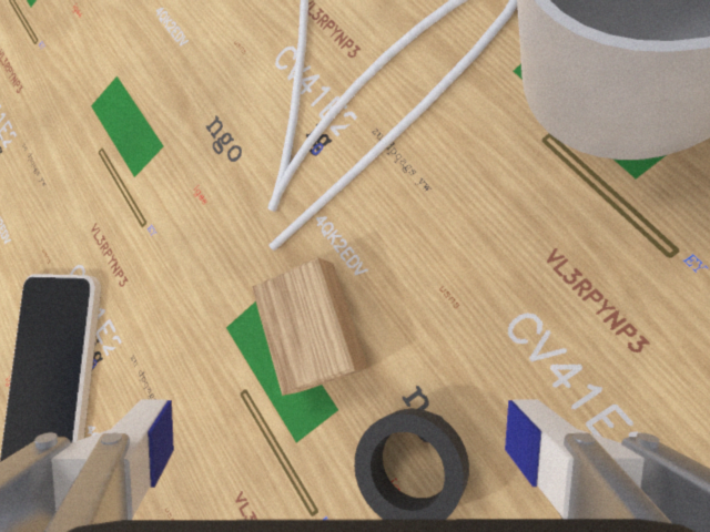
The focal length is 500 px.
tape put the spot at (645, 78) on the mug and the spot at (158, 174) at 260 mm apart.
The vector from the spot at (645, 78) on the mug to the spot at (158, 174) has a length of 260 mm.
